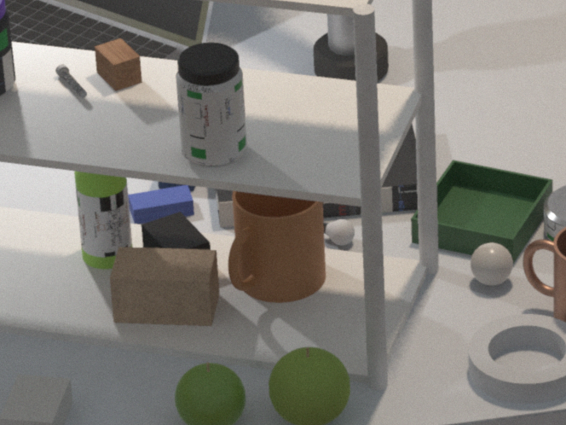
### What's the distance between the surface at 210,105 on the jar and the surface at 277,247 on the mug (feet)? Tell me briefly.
Roughly 0.8 ft in a straight line.

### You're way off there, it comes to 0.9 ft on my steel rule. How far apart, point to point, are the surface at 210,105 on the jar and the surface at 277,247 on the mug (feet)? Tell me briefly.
0.9 ft

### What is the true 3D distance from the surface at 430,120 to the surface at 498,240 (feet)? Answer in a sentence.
It comes to 0.7 ft.

